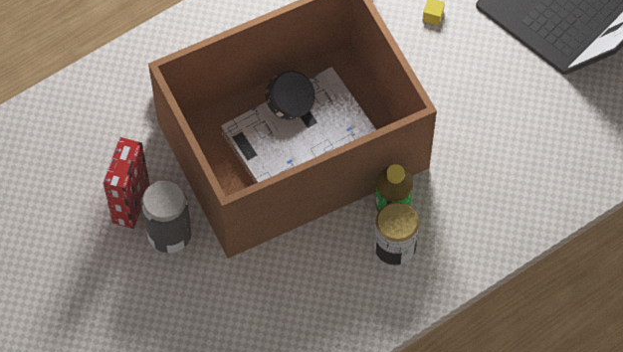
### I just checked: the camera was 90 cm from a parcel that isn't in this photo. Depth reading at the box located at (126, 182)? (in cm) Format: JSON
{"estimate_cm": 306}

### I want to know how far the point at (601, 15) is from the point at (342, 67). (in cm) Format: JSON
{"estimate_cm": 49}

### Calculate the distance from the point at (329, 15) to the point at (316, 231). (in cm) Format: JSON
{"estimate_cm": 39}

